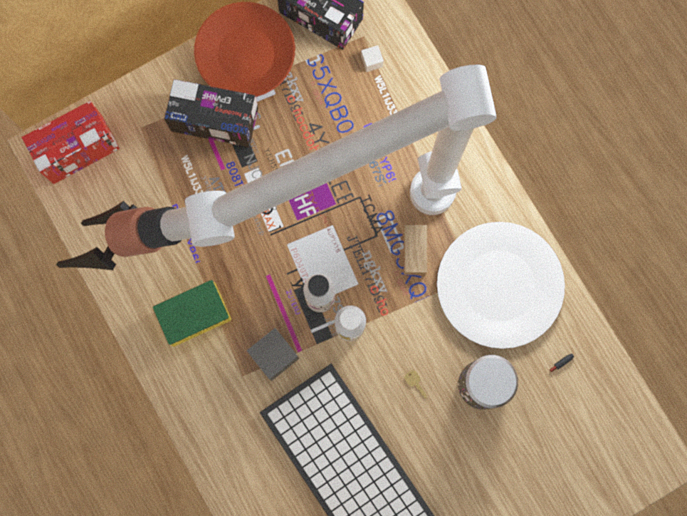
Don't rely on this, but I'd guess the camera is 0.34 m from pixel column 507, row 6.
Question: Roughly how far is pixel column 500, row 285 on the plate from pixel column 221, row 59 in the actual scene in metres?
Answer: 0.56

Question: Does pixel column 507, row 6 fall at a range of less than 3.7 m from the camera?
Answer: Yes

